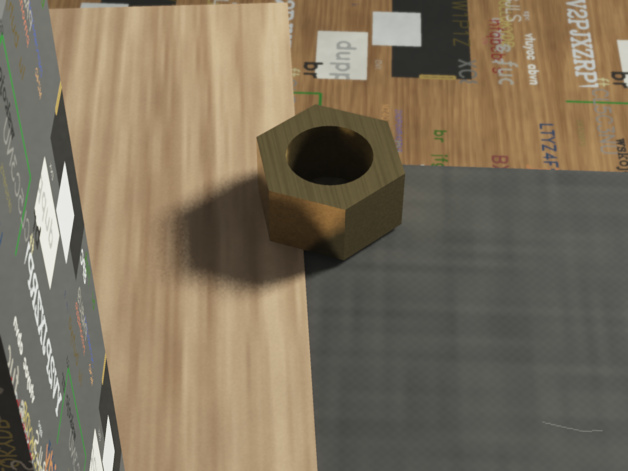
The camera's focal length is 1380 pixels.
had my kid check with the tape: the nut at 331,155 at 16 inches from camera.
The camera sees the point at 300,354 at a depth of 14.4 inches.
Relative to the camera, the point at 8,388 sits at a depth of 7.9 inches.
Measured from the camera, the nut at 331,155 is 16 inches away.
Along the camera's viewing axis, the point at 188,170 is 16.3 inches out.
